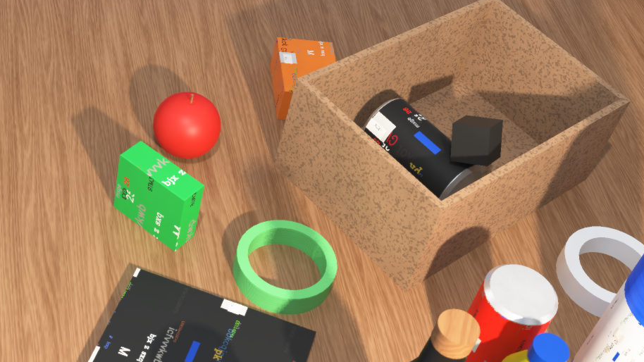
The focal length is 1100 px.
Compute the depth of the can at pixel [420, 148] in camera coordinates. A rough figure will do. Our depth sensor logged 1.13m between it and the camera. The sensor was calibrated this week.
1.13m, as you mentioned.
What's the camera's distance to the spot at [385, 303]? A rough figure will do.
The camera is 1.06m from the spot at [385, 303].
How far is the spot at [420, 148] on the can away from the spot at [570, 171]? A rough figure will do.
0.18m
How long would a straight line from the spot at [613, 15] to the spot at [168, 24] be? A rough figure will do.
Straight line: 0.61m.
